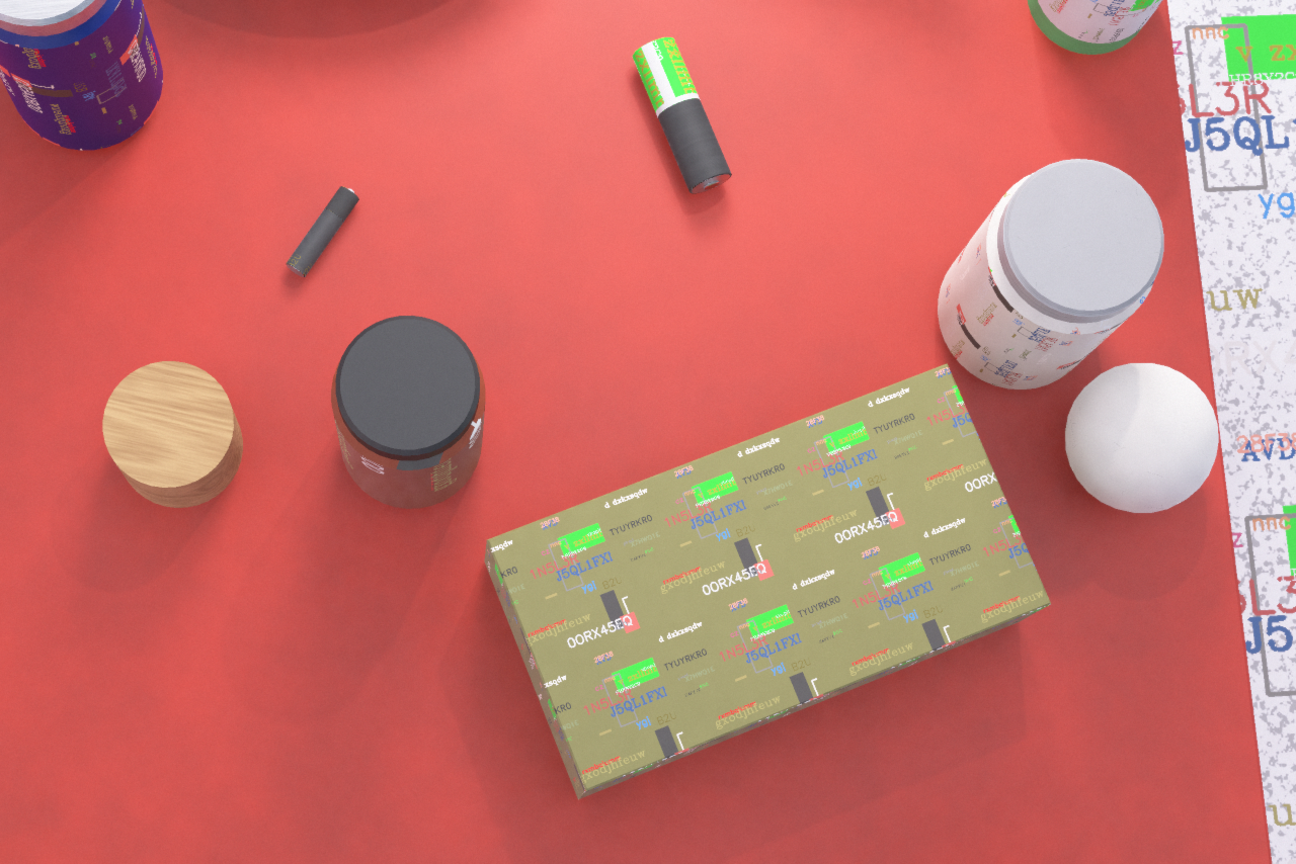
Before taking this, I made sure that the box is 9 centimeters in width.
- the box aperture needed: 9 centimeters
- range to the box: 81.5 centimeters
